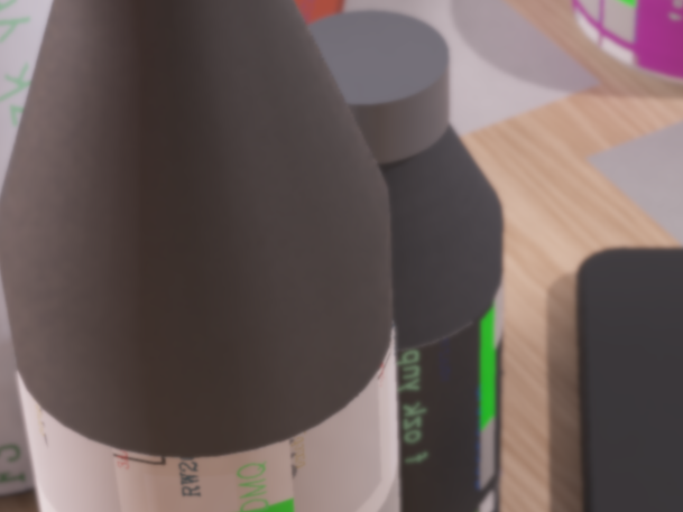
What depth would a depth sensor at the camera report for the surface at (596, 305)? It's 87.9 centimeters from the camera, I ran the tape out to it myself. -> 87.9 centimeters
